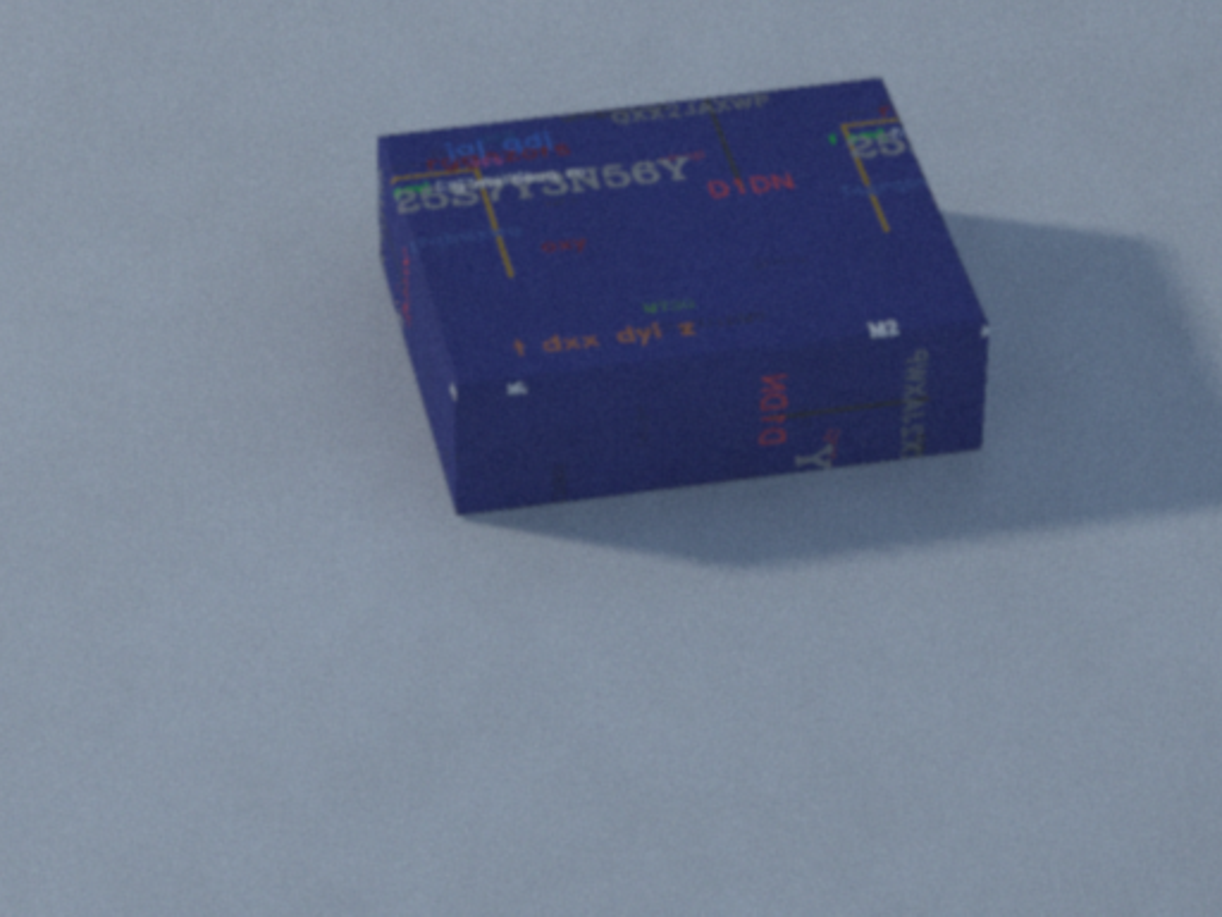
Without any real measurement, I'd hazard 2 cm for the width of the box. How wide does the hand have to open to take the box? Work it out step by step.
Depth ≈ 91.2 cm
Endpoints: (401, 328), (959, 258)
Span in pixels = √((959 - 401)² + (328 - 258)²) = 562 px
Focal length ≈ 5630 px
True span = depth × span in pixels / focal length = 91.2 × 562 / 5630 = 9.1 cm
